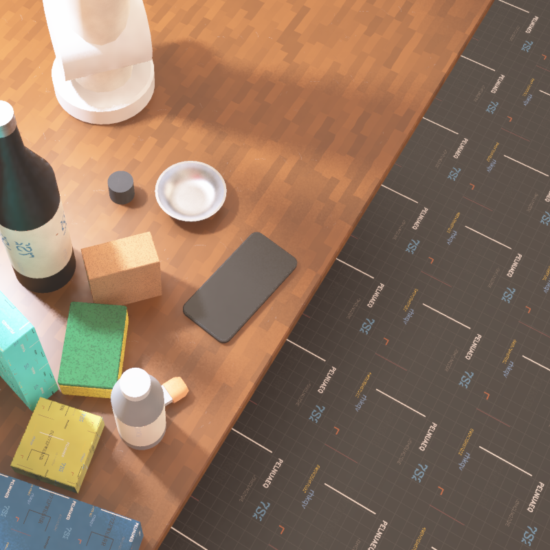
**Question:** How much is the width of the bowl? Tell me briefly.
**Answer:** 89 mm wide.

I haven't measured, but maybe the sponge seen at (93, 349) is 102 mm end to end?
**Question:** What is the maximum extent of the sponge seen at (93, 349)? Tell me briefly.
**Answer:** Roughly 106 mm at its longest.

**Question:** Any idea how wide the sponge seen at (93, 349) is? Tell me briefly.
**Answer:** 69 mm

